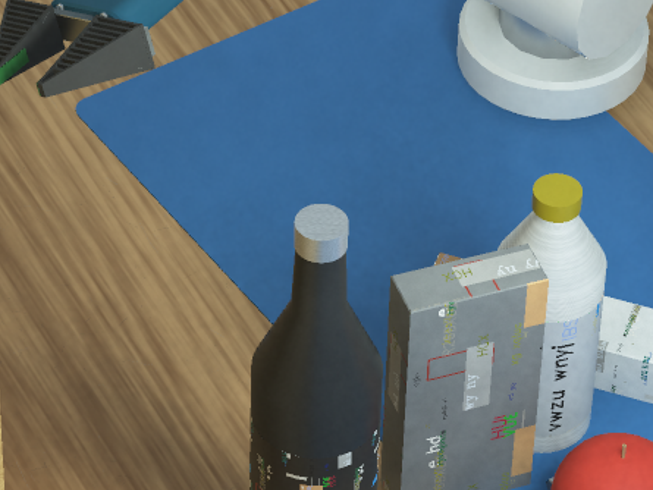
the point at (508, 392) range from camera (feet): 7
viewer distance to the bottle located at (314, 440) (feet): 7
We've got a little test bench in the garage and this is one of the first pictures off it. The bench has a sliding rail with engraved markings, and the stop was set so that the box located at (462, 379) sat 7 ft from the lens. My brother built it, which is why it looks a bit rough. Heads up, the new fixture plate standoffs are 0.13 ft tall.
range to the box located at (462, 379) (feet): 7
